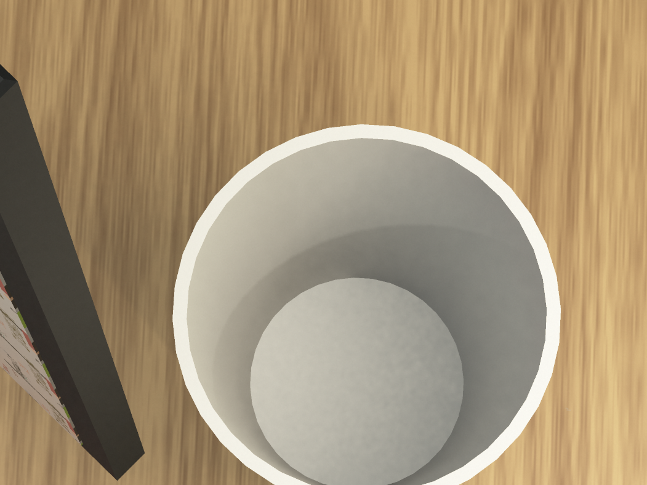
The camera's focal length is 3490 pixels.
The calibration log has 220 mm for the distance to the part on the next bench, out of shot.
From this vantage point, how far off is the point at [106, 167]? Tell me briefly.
Measured from the camera, the point at [106, 167] is 863 mm away.
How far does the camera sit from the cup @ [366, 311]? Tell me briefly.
The cup @ [366, 311] has a depth from the camera of 853 mm.
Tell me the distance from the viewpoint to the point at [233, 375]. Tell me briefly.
The point at [233, 375] has a depth from the camera of 816 mm.
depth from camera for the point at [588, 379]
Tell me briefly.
Measured from the camera, the point at [588, 379] is 854 mm away.
